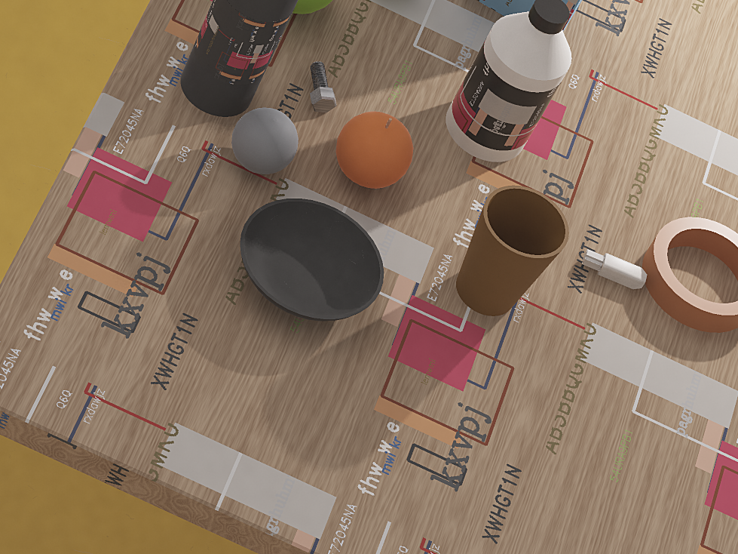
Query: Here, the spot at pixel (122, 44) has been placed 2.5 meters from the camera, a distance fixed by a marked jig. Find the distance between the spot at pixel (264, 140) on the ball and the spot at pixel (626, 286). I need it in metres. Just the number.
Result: 0.24
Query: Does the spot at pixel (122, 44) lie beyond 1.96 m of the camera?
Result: yes
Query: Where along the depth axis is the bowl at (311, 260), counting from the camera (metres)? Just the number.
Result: 1.73
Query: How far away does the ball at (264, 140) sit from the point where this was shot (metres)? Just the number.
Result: 1.74
